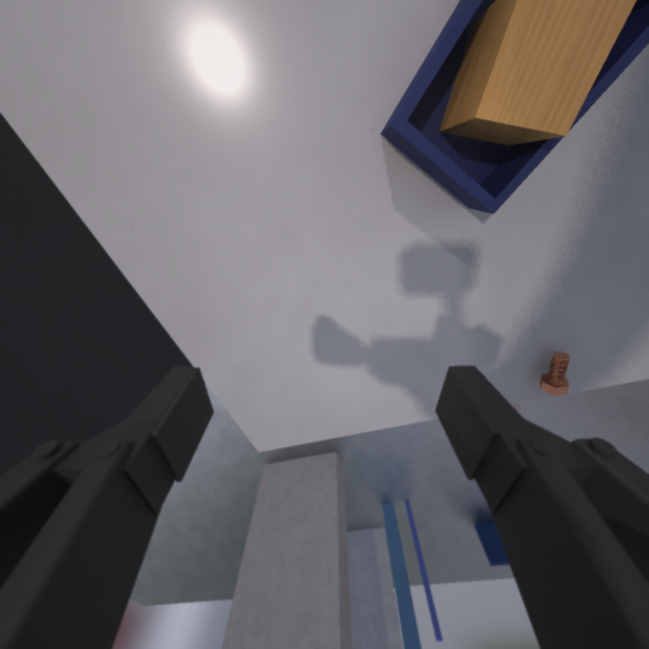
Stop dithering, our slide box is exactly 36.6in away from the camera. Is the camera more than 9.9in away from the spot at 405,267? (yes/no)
no

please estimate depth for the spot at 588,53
4.1in

